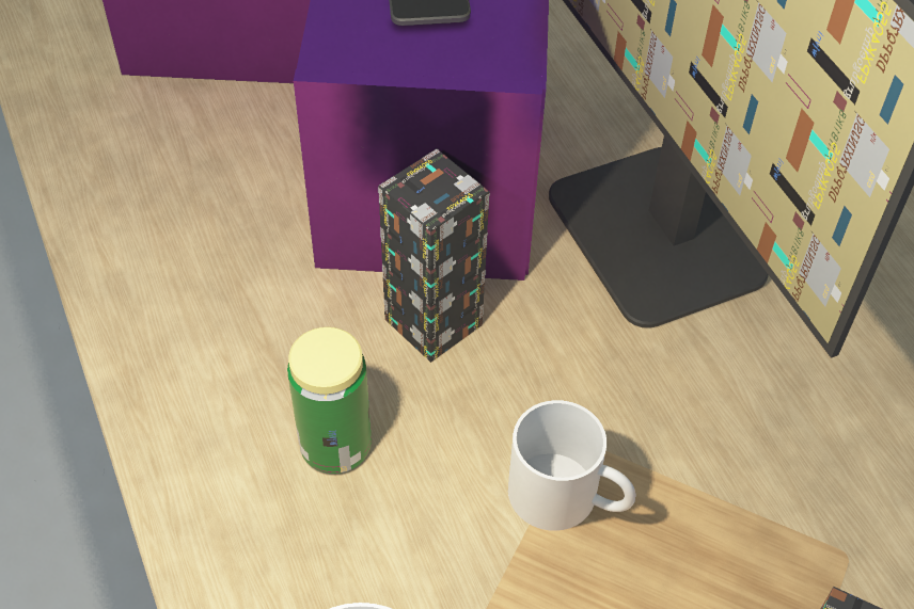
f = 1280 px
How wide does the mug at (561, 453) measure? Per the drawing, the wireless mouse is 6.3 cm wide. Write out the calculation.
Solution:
Distance ≈ 115.9 cm
Edge pixels: (508, 480), (604, 449)
Size in the image = √((604 − 508)² + (480 − 449)²) = 101 px
True size = distance × size in the image / focal length = 115.9 × 101 / 1280 = 9.1 cm
